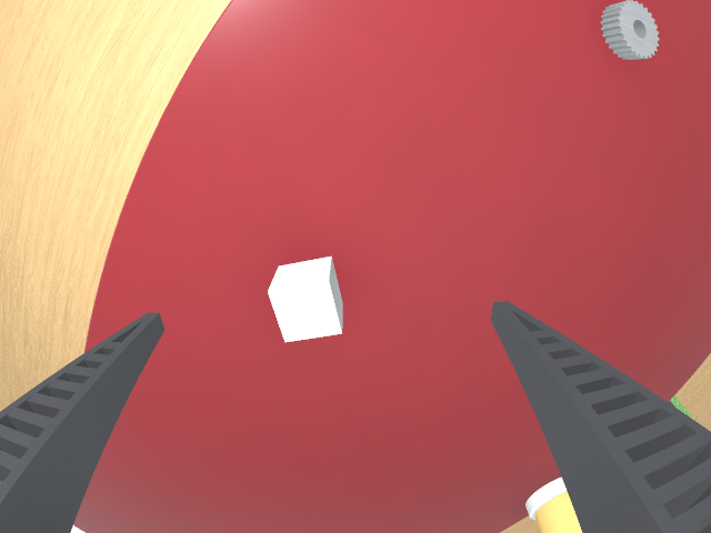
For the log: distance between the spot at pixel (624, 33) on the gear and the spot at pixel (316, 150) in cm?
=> 20.1
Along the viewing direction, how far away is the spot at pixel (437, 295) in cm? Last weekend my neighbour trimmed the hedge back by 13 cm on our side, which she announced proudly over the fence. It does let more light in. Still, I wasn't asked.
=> 22.1
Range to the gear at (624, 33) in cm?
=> 13.5
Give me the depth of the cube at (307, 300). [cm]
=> 18.3
